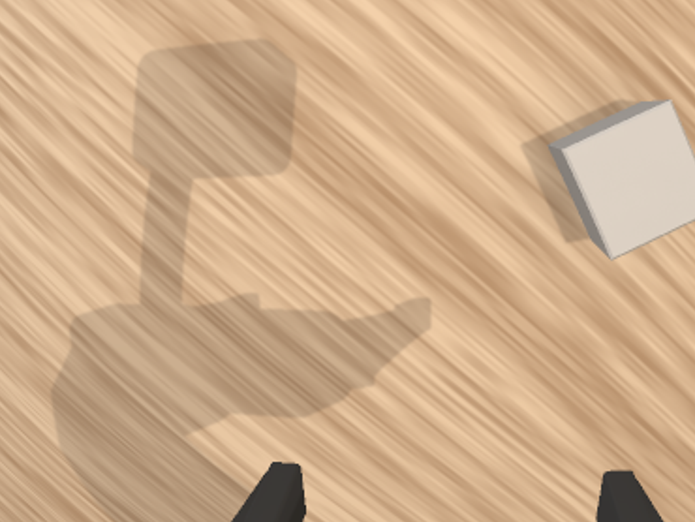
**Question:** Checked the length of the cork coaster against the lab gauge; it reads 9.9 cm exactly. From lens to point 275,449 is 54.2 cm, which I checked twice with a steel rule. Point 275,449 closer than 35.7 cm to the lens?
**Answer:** No.

